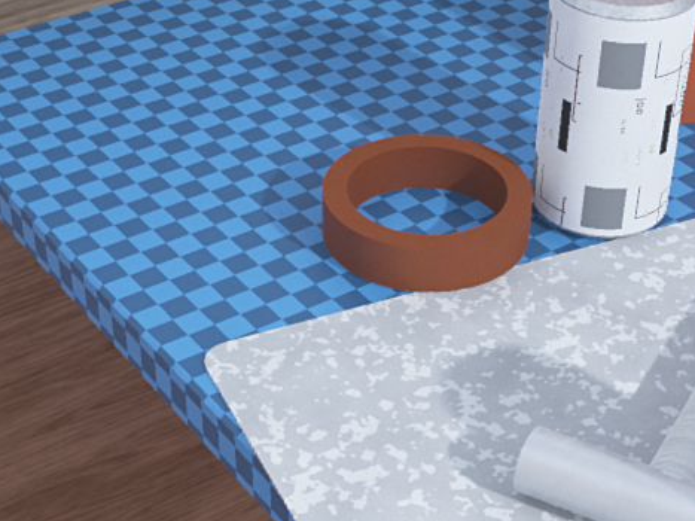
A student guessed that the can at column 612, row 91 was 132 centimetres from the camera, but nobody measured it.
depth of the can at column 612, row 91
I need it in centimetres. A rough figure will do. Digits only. 70
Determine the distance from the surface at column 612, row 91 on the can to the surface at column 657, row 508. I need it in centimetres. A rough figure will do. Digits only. 21
